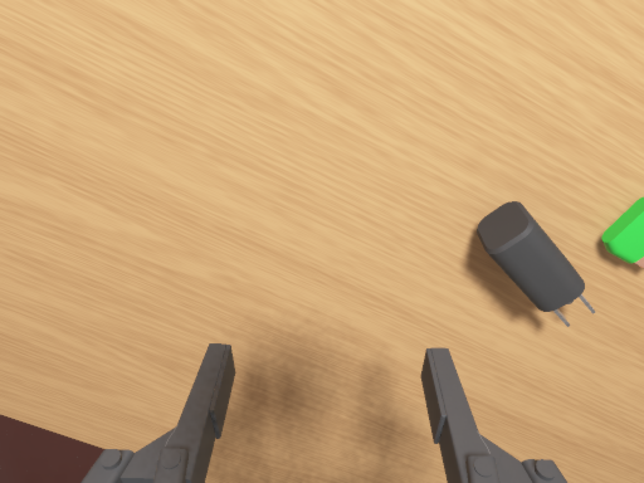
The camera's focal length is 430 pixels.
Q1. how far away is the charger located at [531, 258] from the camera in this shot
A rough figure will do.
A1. 18 cm

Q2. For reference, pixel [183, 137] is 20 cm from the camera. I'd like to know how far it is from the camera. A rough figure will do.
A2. 20 cm

